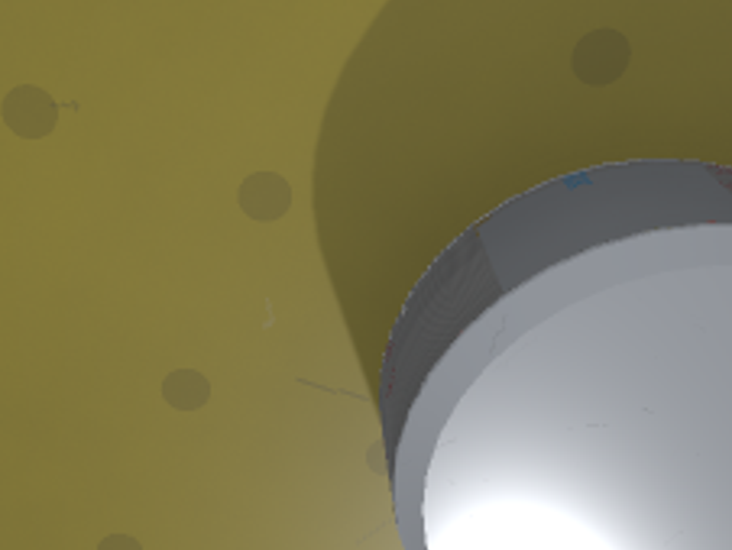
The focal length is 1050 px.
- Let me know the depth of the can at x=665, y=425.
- 6.1 inches.
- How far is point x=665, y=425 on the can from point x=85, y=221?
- 3.8 inches.
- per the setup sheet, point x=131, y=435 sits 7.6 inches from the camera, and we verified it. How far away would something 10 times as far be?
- 76 inches.
